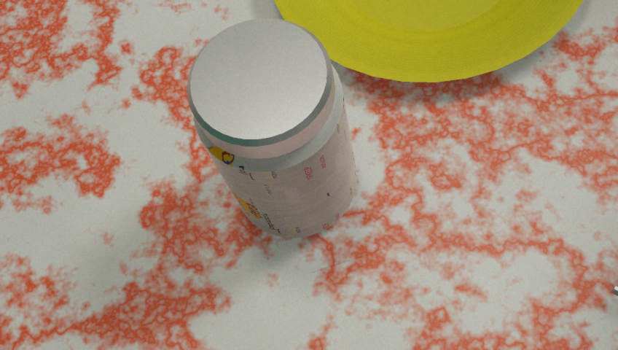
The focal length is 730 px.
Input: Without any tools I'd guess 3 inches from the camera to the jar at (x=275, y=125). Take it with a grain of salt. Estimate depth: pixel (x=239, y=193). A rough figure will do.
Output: approx. 13 inches
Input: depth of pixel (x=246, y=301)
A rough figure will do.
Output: approx. 14 inches
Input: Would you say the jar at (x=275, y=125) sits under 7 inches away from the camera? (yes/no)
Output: no
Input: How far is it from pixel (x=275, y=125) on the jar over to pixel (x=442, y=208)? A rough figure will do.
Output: approx. 5 inches
